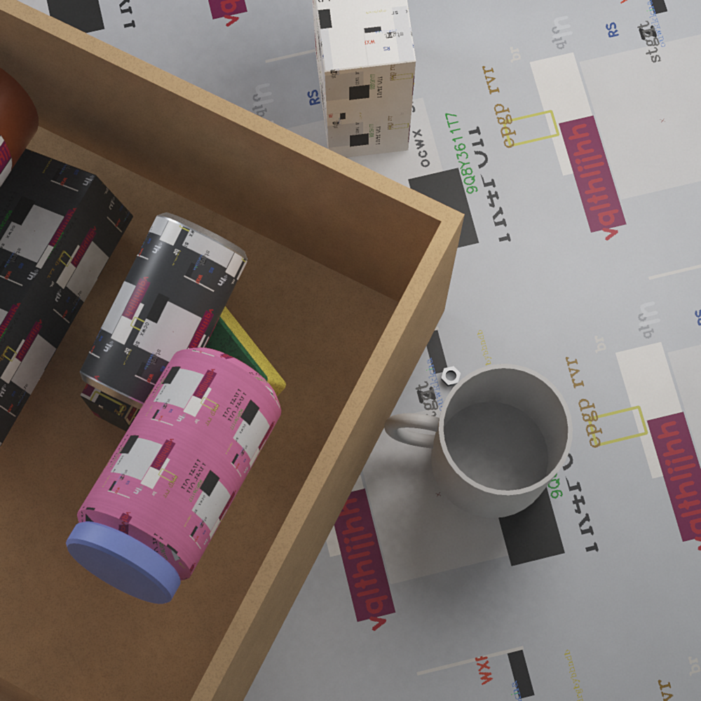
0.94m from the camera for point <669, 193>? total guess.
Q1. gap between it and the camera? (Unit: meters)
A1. 1.154

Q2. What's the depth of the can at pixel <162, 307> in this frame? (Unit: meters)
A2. 0.944

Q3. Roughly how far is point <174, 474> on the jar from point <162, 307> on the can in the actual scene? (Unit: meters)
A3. 0.126

